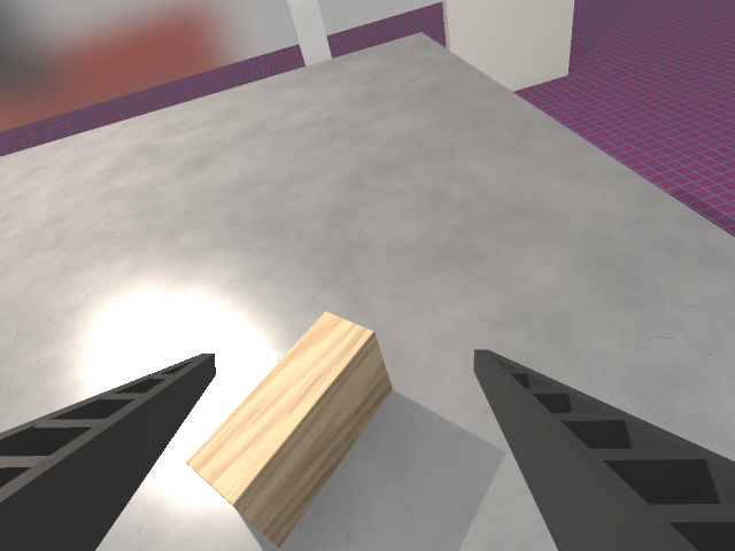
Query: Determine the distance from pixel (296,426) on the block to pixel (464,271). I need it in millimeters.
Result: 159 millimeters
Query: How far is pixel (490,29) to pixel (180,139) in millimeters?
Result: 1917 millimeters
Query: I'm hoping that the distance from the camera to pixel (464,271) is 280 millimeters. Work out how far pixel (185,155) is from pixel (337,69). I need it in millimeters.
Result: 288 millimeters
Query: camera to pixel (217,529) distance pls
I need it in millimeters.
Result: 196 millimeters
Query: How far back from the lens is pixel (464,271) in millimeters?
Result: 285 millimeters
